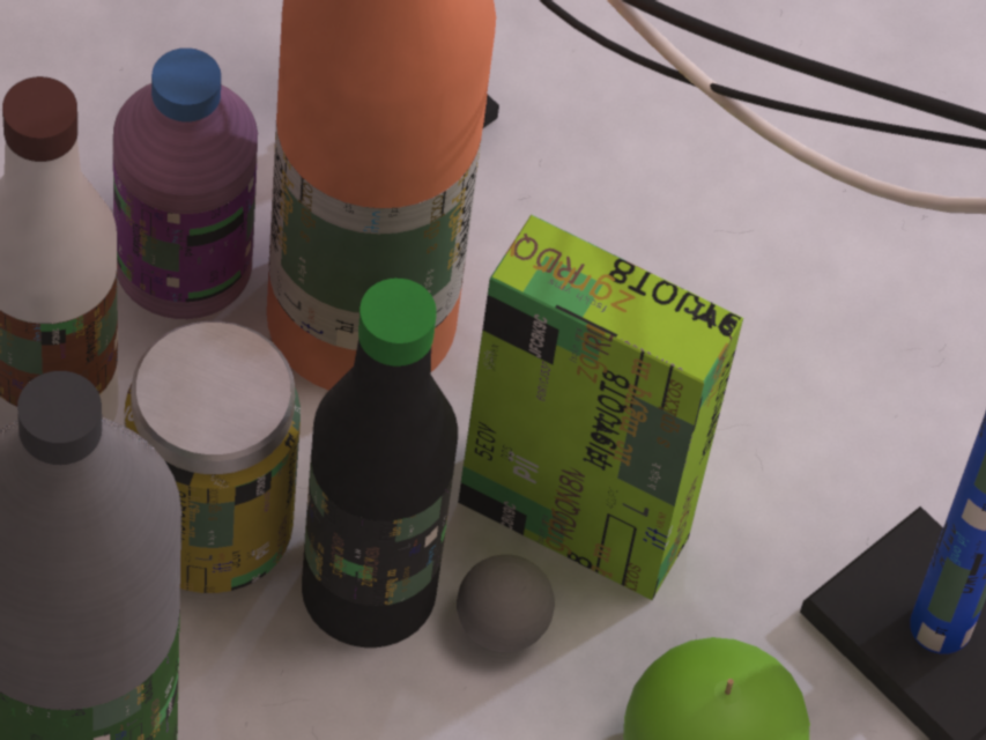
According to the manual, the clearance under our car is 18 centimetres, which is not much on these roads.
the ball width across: 4 centimetres
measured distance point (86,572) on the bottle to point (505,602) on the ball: 29 centimetres
